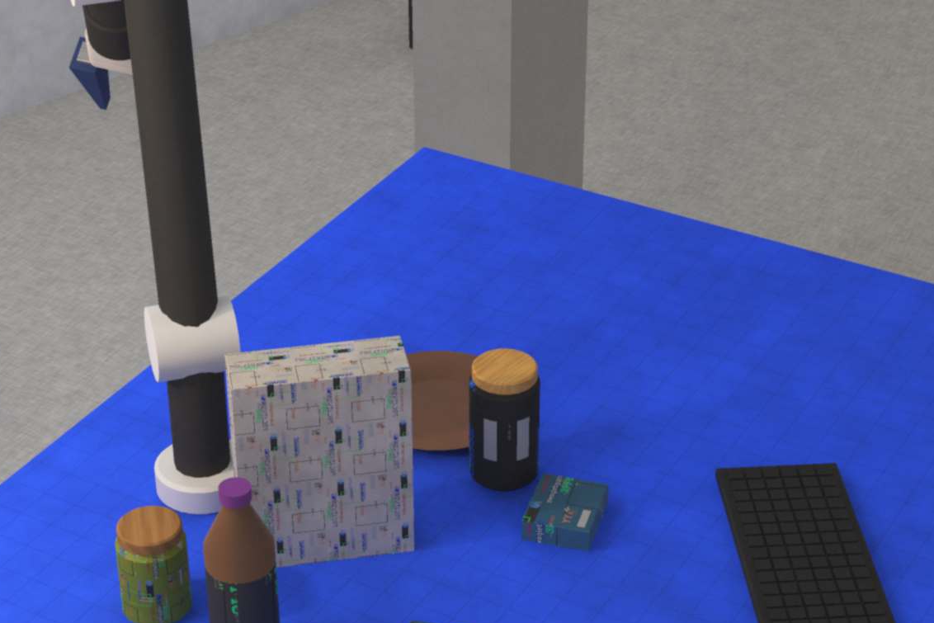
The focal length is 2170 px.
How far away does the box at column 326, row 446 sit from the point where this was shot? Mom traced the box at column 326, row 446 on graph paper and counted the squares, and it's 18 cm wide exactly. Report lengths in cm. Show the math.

Actual size ≈ 18.0 cm (from the question)
Edge pixels: (233, 462), (412, 443)
Size in the image = √((412 − 233)² + (462 − 443)²) = 180 px
Depth = focal length × actual size / size in the image = 2170 × 18.0 / 180 = 217.0 cm
